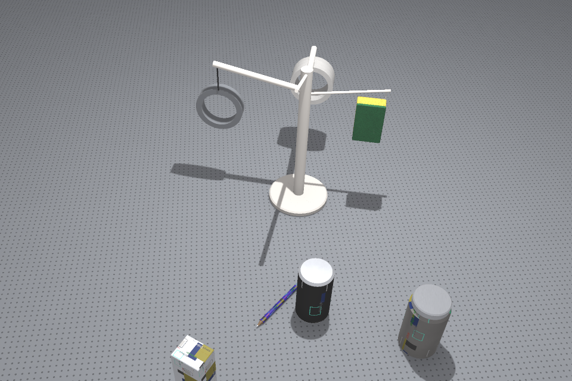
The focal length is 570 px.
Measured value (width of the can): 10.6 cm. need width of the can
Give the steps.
Actual size ≈ 10.6 cm, as given
No estimate is needed, so the answer is 10.6 cm.
